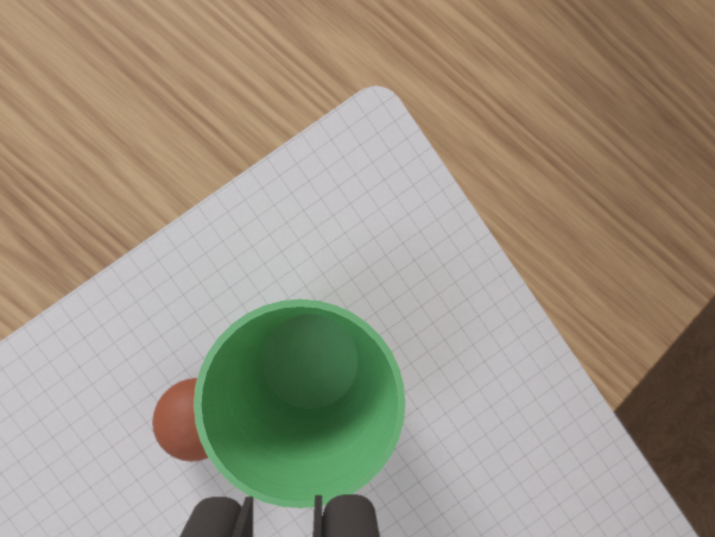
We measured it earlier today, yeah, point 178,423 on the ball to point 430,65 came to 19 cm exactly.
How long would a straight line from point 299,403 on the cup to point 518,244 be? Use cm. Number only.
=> 12
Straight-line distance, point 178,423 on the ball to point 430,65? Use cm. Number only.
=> 19
